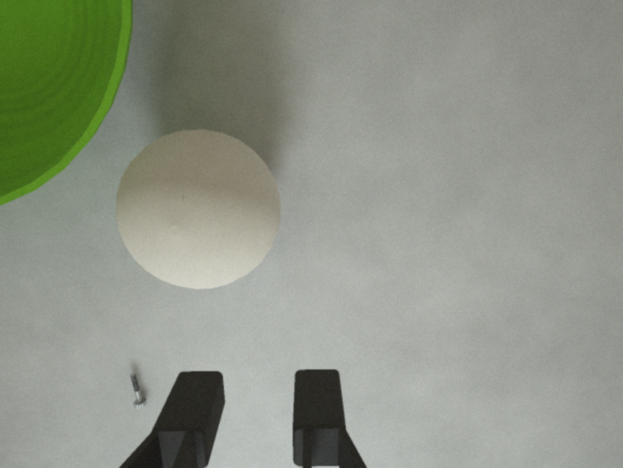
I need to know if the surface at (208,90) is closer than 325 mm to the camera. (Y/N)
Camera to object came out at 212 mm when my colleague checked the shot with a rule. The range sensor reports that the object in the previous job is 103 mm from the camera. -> Y
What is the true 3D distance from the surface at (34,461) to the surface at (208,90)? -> 279 mm
